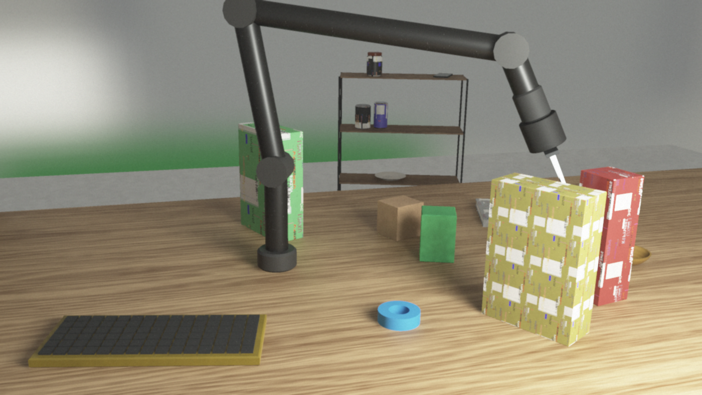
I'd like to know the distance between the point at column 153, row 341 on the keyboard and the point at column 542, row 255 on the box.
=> 55.9 centimeters
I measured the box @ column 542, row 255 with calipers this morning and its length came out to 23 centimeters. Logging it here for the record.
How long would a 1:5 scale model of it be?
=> 4.6 centimeters
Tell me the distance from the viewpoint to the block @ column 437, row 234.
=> 128.2 centimeters
